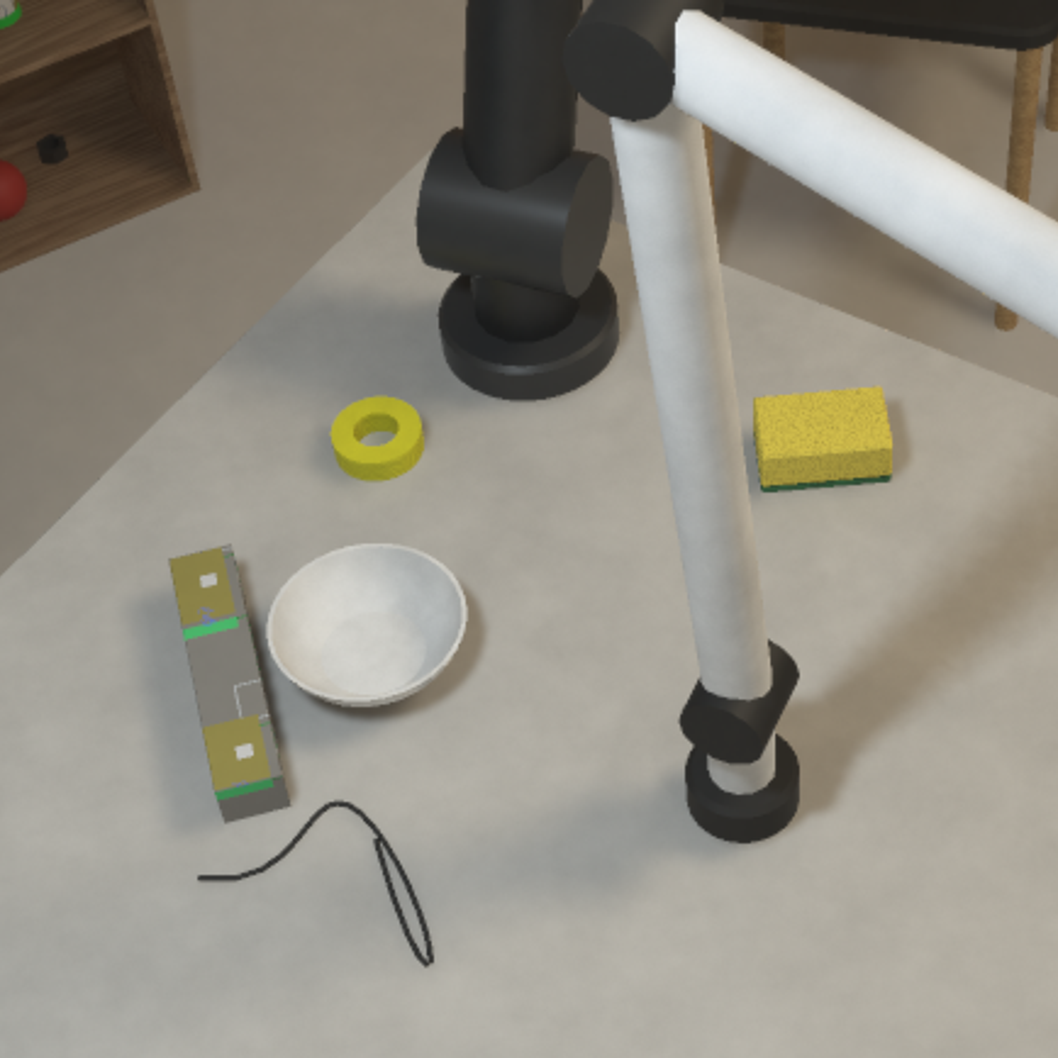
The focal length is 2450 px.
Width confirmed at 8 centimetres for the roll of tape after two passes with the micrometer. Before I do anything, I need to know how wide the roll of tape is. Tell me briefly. The width of the roll of tape is 8 centimetres.
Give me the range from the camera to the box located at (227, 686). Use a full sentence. Measured from the camera, the box located at (227, 686) is 196 centimetres away.
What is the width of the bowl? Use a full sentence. The physical width of the bowl comes out to 15 centimetres.
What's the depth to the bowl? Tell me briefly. The camera is separated from the bowl by 204 centimetres.
